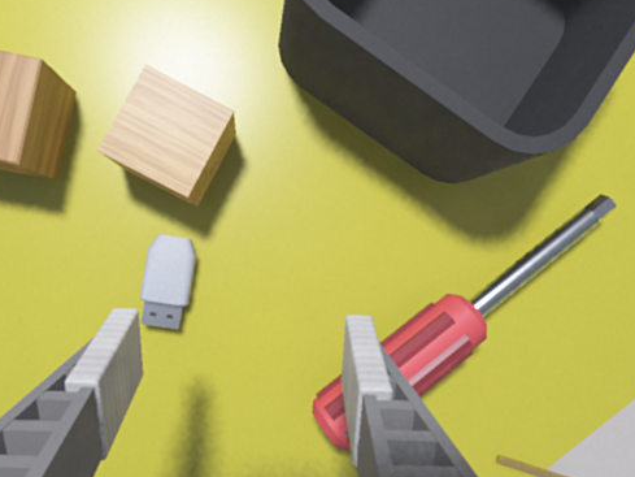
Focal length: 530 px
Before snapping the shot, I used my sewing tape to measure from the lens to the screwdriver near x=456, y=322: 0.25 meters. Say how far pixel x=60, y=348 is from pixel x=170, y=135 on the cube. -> I get 0.12 meters.
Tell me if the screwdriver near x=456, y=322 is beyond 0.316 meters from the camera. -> Nope.
